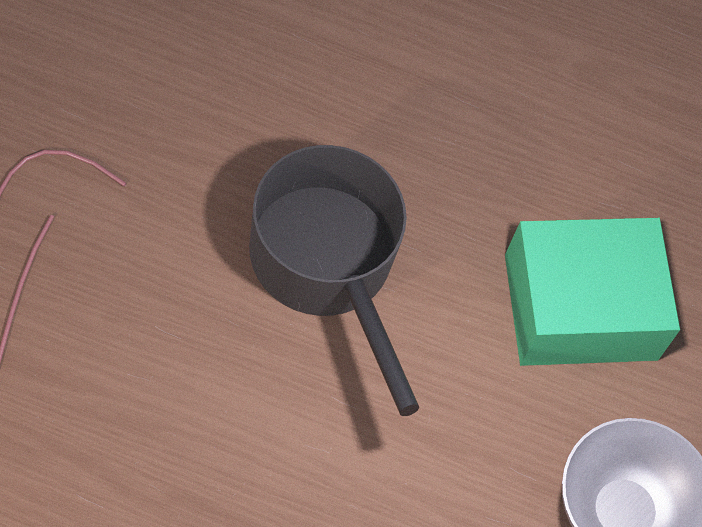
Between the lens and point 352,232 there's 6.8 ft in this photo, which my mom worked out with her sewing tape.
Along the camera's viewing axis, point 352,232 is 6.8 ft out.
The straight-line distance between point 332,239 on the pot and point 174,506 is 1.2 ft.
